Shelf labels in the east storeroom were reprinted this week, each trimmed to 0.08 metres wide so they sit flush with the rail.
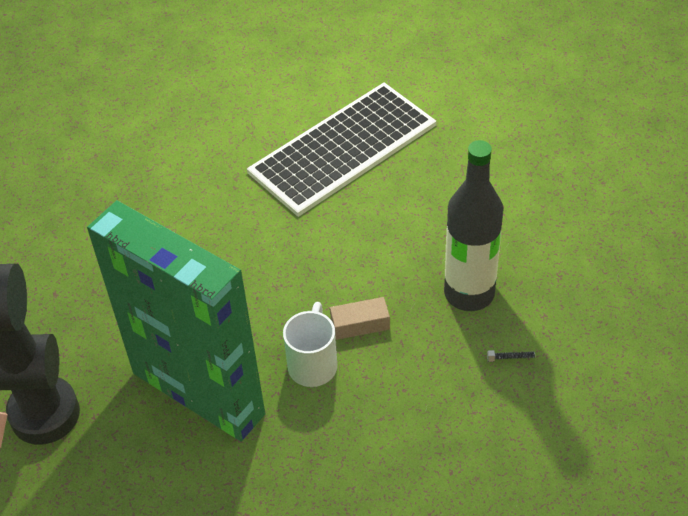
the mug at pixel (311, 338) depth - 1.68 metres.
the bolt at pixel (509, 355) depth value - 1.66 metres.
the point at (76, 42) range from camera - 2.14 metres.
